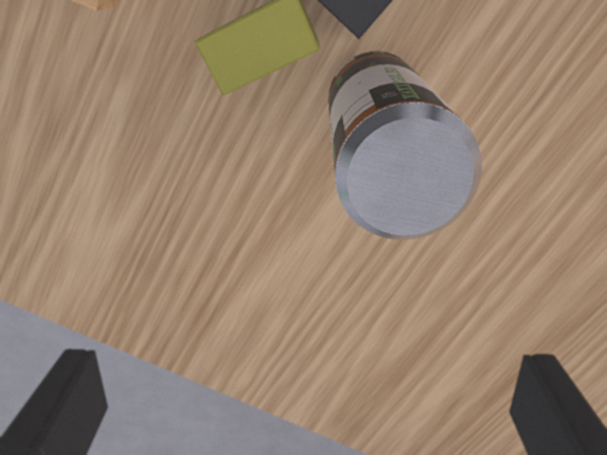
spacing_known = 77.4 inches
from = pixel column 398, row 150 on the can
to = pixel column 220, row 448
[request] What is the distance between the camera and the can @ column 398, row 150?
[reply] The distance from the camera to the can @ column 398, row 150 is 8 inches.
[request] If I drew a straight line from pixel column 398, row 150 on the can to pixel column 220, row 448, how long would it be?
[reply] Measured point to point, pixel column 398, row 150 on the can and pixel column 220, row 448 are 77.4 inches apart.
